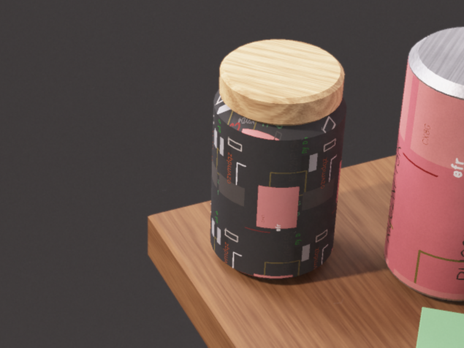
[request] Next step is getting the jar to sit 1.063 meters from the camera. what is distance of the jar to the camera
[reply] 0.588 meters
